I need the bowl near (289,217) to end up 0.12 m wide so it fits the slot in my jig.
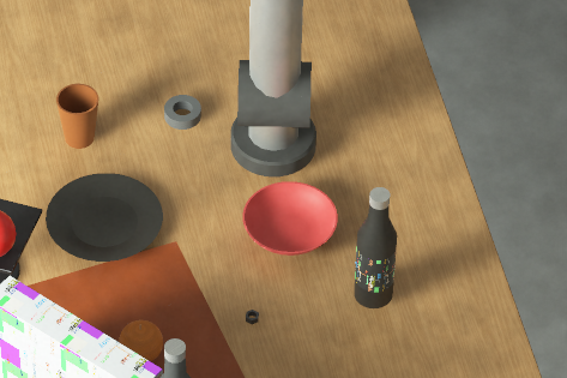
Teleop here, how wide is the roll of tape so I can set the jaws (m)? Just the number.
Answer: 0.06
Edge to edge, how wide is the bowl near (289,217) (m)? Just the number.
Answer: 0.15
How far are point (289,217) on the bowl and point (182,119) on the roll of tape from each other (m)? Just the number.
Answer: 0.26
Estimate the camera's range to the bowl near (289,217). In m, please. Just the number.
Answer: 4.45
